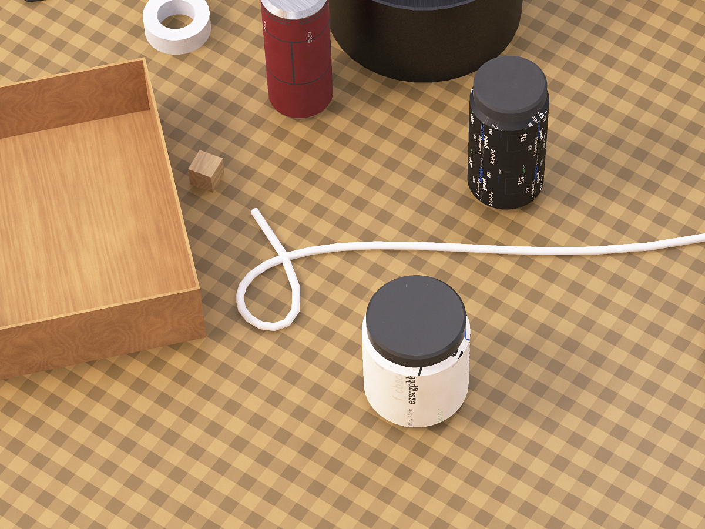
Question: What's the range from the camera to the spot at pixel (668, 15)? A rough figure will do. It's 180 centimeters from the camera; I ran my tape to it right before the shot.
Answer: 180 centimeters

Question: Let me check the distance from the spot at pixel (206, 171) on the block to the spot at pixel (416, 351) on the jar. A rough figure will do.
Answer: 25 centimeters

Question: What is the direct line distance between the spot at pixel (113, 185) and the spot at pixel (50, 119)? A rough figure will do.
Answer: 7 centimeters

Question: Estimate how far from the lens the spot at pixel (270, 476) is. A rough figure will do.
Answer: 159 centimeters

